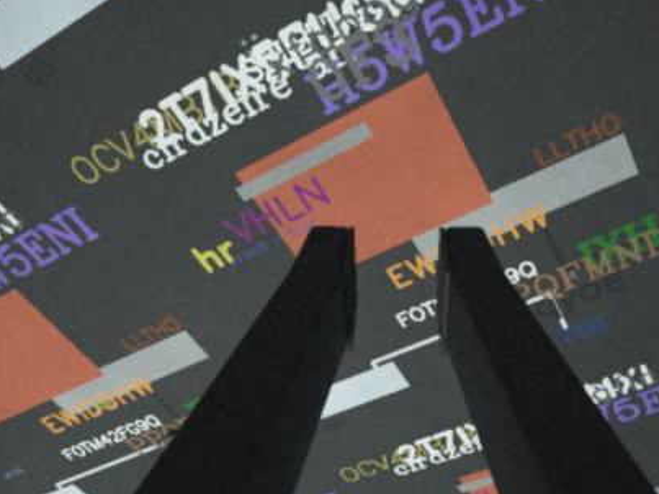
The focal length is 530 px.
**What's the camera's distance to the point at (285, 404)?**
8.5 centimeters.

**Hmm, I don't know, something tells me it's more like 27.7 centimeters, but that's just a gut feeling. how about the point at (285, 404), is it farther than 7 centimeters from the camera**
Yes

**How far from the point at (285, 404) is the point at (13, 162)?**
Estimated: 21.6 centimeters.

